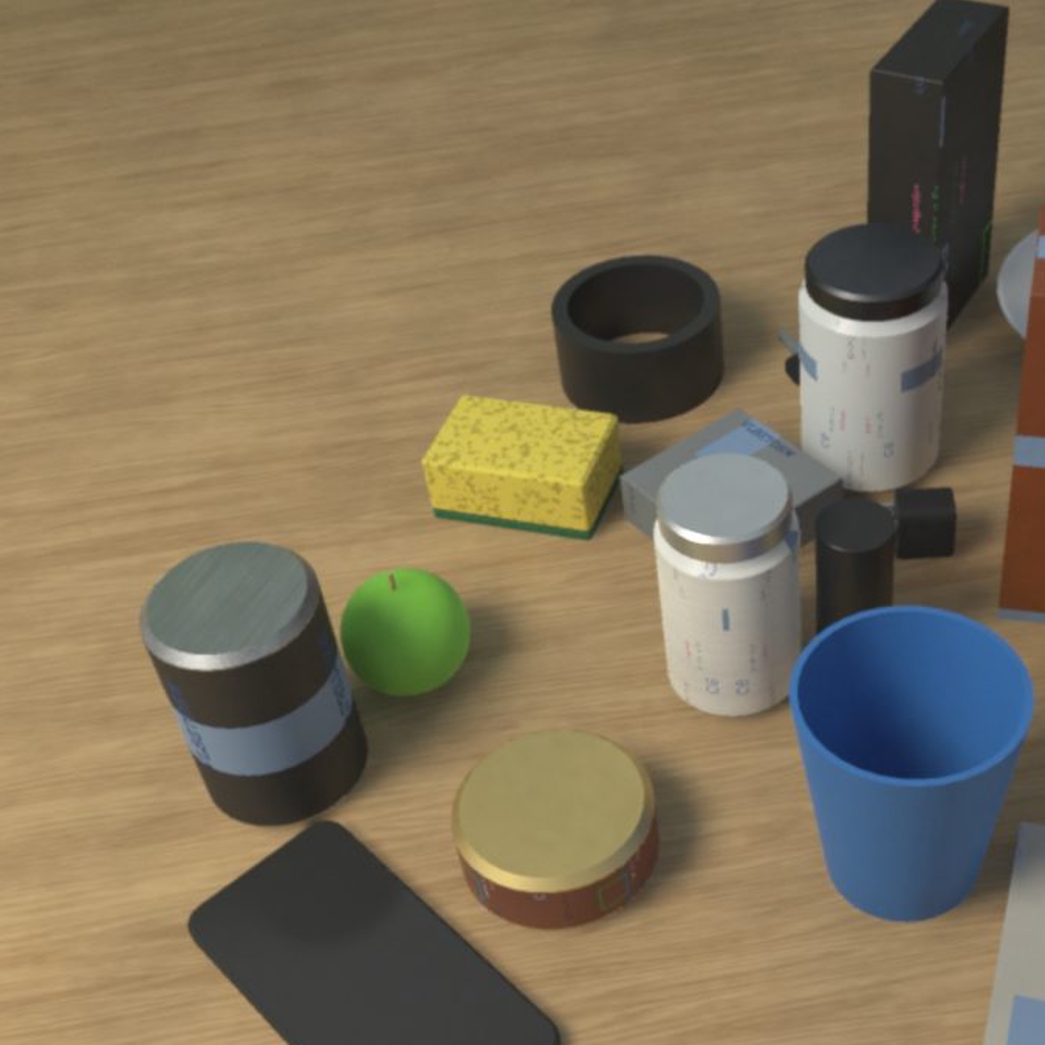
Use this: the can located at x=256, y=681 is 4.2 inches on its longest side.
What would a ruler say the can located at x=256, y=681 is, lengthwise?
4.2 inches, as you mentioned.
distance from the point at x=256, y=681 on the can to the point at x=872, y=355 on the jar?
Straight line: 11 inches.
